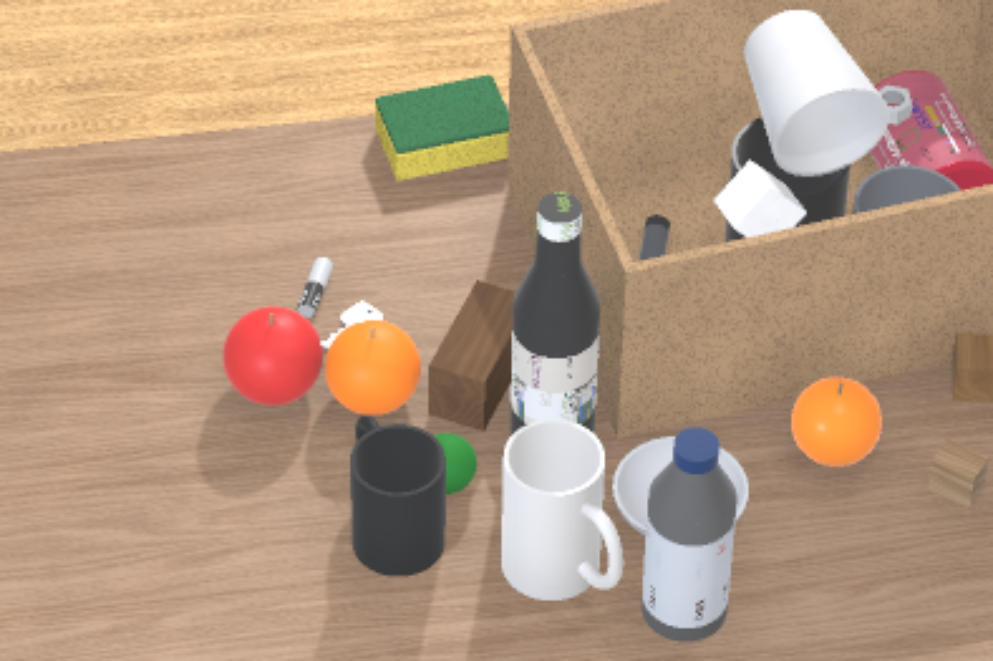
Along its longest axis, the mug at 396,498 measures 0.1m.
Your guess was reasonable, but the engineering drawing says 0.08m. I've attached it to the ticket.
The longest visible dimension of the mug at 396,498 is 0.08m.
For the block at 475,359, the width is 0.04m.
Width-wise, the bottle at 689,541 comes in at 0.04m.
